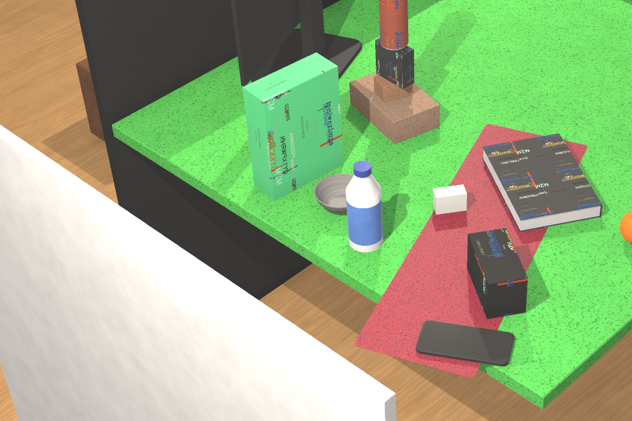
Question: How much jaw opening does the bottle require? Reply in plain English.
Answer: Probably around 0.06 m.

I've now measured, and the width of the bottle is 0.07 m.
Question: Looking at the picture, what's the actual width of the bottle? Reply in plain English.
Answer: It's 0.07 m, as stated.

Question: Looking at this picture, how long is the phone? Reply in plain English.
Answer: 0.18 m.

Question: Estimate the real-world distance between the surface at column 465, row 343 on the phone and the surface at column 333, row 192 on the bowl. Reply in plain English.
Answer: Straight line: 0.55 m.

